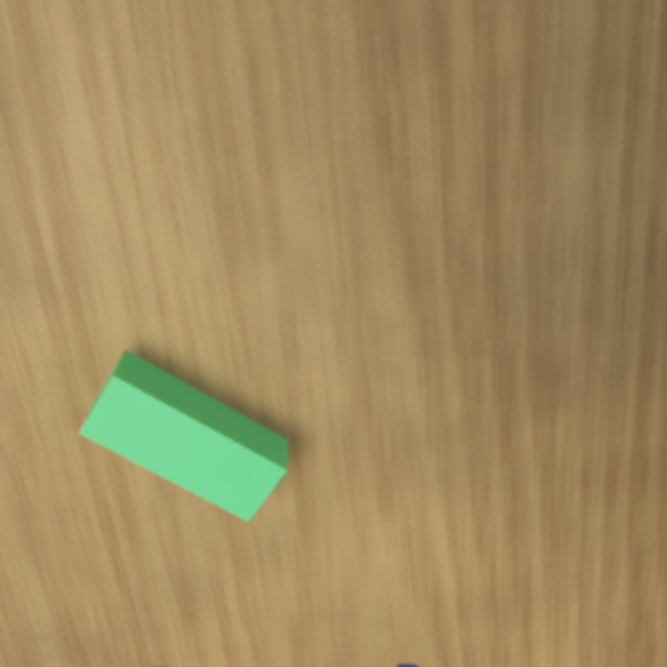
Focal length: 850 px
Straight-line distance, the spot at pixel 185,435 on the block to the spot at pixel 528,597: 0.118 m.
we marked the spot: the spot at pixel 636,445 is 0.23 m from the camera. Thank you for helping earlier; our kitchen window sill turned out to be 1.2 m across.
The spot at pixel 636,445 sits 0.23 m from the camera.
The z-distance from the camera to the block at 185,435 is 0.206 m.
